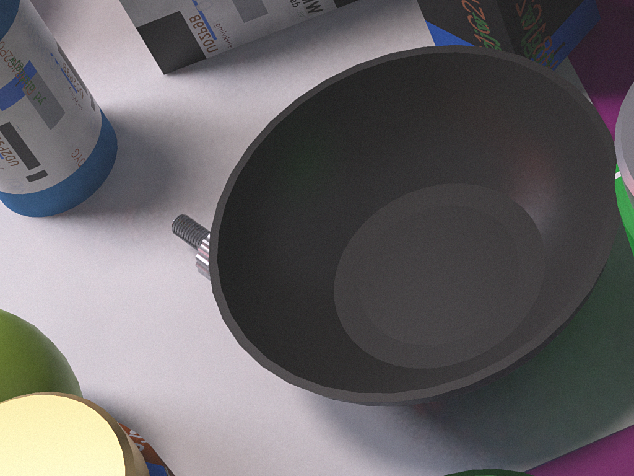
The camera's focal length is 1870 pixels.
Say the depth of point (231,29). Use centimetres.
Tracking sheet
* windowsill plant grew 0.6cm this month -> 68.5cm.
